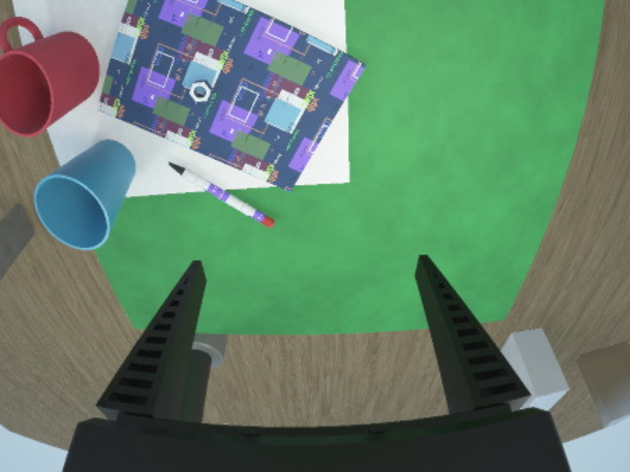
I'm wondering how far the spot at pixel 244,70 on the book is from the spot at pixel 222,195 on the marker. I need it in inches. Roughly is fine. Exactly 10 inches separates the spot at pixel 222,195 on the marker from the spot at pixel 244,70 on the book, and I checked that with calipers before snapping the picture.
10 inches
